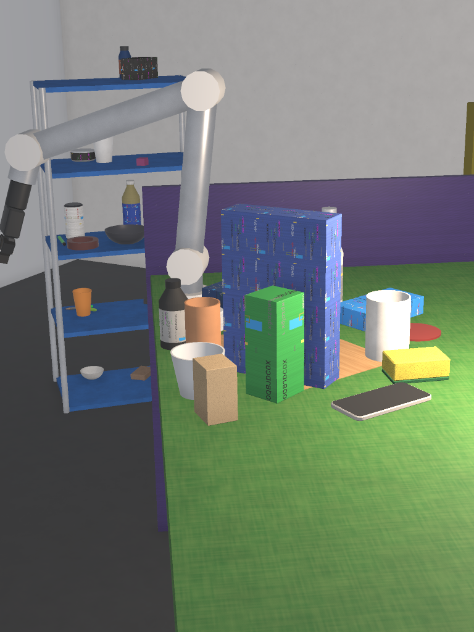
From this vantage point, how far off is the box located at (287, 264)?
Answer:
164 centimetres
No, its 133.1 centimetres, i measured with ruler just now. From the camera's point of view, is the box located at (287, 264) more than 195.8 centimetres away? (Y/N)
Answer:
N
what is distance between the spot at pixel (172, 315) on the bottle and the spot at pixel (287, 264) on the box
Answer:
25 centimetres
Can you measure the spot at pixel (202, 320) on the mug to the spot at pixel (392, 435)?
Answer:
36.6 centimetres
